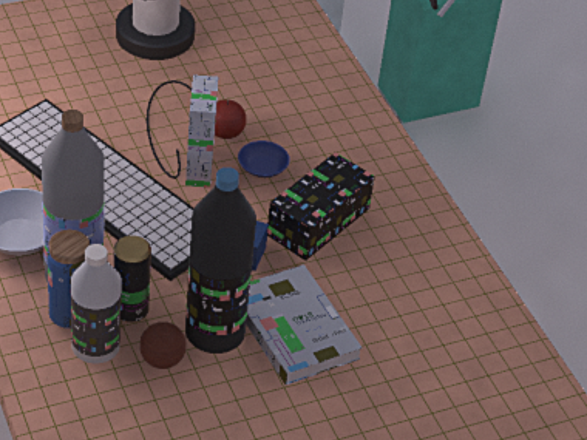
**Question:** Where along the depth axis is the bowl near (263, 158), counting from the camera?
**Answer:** Approximately 8.5 feet.

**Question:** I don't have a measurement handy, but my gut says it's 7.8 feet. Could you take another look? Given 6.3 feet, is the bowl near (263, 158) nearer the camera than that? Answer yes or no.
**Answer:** No.

